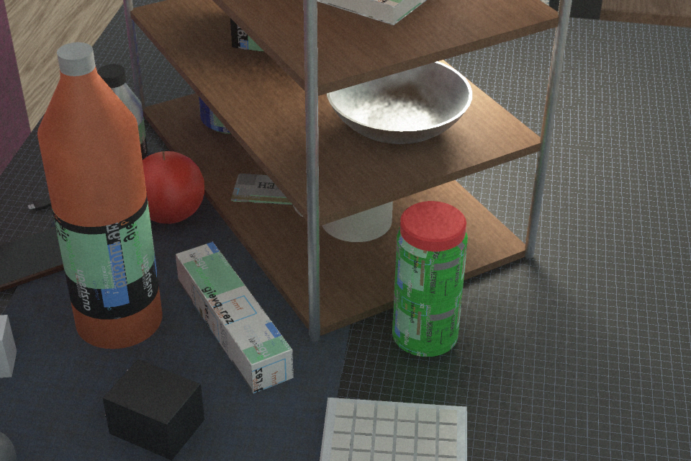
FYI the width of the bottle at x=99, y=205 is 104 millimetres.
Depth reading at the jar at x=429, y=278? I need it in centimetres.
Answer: The depth is 123 centimeters.
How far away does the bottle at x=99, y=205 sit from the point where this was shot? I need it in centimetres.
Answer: Depth: 118.8 centimeters.
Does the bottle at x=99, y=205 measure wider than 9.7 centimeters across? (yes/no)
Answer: Yes.
